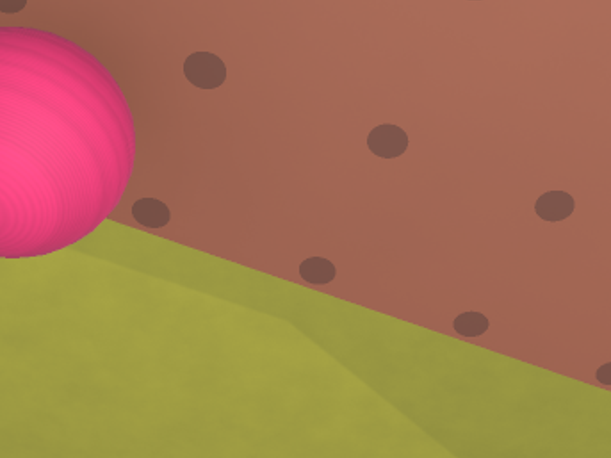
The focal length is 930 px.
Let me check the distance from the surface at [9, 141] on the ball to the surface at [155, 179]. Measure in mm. 53
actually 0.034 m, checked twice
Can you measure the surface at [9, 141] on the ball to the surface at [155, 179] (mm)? 34
